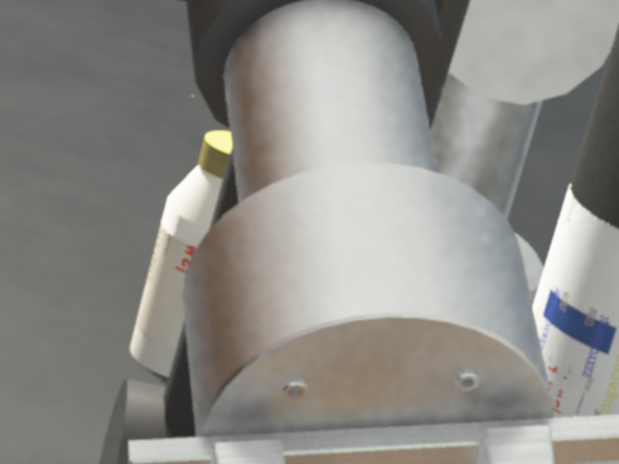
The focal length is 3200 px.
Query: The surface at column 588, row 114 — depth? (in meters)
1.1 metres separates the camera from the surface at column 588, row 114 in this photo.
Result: Depth: 1.1 metres.
